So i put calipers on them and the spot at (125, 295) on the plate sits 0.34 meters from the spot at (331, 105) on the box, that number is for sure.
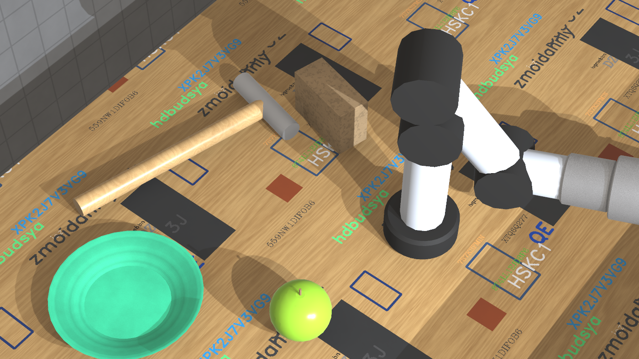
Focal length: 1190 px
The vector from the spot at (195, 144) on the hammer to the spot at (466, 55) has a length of 0.398 meters.
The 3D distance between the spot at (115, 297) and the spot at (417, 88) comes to 0.44 meters.
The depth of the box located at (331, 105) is 1.465 meters.
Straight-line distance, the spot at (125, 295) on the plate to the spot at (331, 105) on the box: 0.34 meters.
